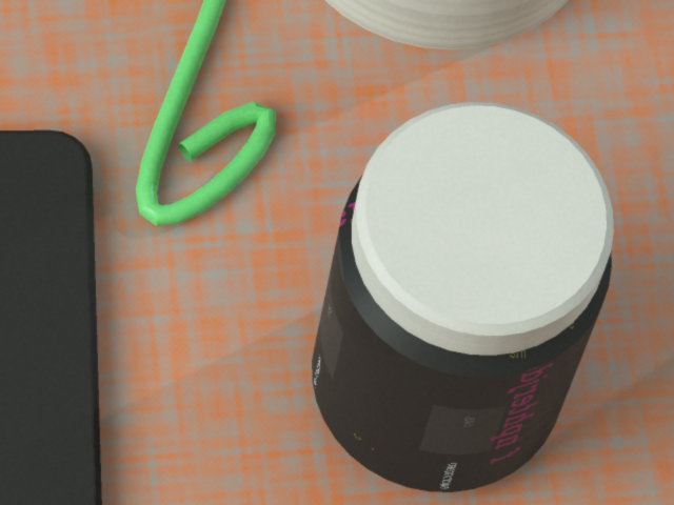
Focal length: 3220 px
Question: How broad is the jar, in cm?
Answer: Approx. 6.3 cm

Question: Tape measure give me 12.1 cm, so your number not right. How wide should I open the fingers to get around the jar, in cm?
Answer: 12.1 cm

